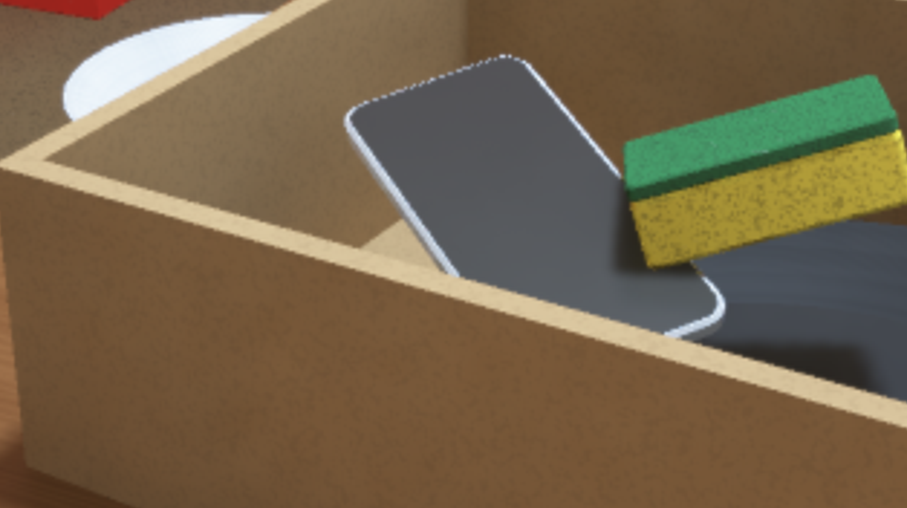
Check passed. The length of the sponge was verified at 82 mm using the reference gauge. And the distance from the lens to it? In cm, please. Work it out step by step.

Physical size = 8.2 cm (from the question)
Edge pixels: (633, 208), (898, 136)
Size in pixels = sqrt((898 - 633)^2 + (208 - 136)^2) = 275 px
Focal length: about 2200 px
Depth = focal length * physical size / size in pixels = 2200 * 8.2 / 275 = 65.6 cm
